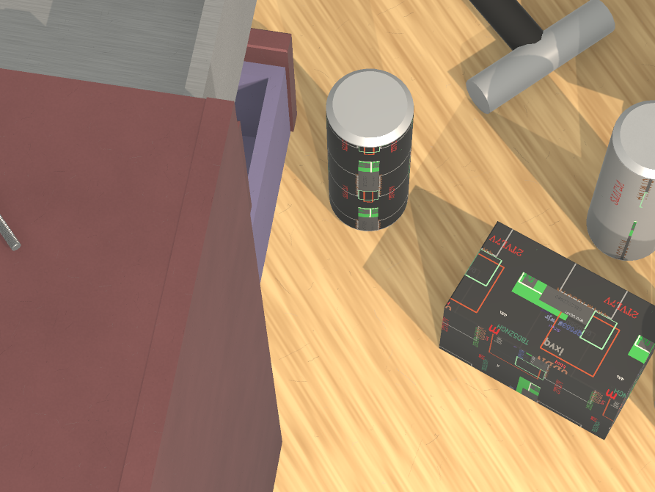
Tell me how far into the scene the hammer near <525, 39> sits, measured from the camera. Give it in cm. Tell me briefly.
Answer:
Maybe 116.7 cm.
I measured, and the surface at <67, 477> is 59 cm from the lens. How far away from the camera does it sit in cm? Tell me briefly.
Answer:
It's 59 cm.
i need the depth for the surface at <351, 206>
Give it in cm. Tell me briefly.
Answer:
107.9 cm.
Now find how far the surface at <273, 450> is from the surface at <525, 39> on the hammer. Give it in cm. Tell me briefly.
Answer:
It comes to 33.4 cm.
